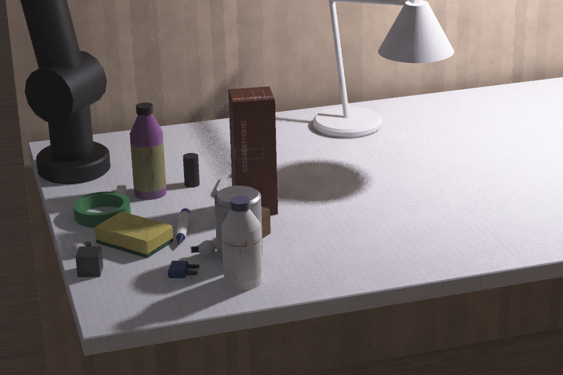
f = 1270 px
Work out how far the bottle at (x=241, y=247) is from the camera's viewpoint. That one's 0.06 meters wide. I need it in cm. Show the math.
True size = 6.0 cm (as stated)
Edges: (222, 243), (261, 242)
Apparent size = sqrt((261 - 222)^2 + (243 - 242)^2) = 39 px
Depth = focal length * true size / apparent size = 1270 * 6.0 / 39 = 195.4 cm
